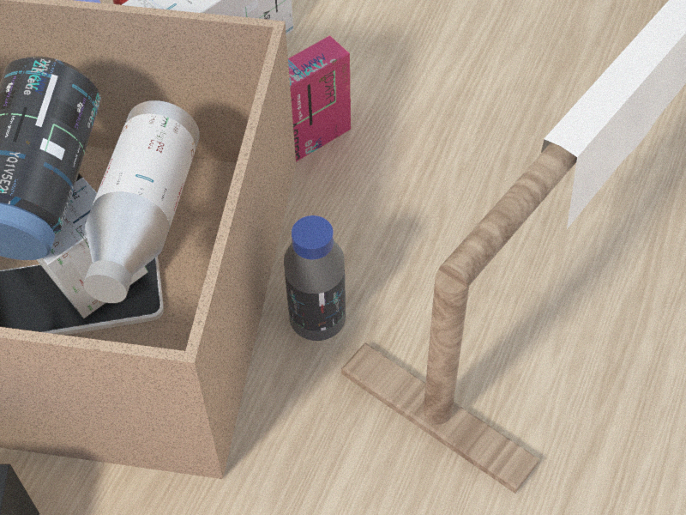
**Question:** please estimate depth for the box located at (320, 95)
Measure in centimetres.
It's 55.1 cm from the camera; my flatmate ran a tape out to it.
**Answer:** 55.1 cm.

